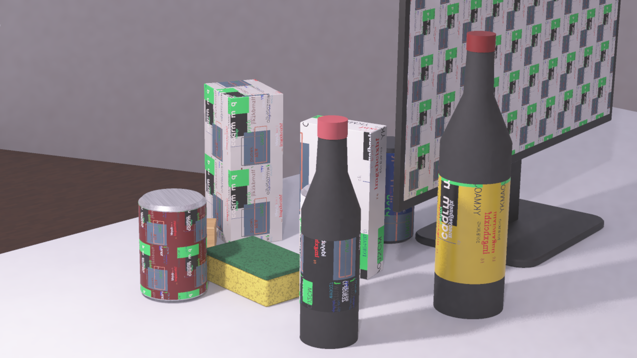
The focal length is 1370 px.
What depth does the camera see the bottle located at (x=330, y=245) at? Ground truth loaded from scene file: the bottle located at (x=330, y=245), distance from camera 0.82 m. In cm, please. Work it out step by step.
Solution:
Distance from the camera = 82.0 cm (from the question)
Answer: 82.0 cm
